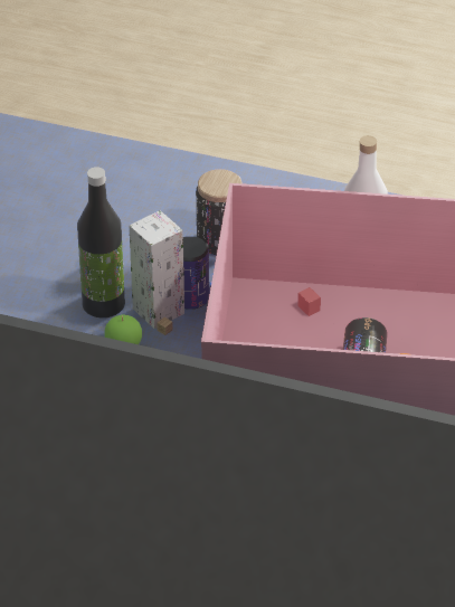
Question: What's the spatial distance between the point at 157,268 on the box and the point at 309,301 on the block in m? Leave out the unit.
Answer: 0.3

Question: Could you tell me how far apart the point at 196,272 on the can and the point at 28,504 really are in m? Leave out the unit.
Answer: 0.5

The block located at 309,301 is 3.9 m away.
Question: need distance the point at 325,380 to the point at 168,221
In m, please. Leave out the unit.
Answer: 0.4

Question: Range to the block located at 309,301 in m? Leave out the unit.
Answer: 3.9

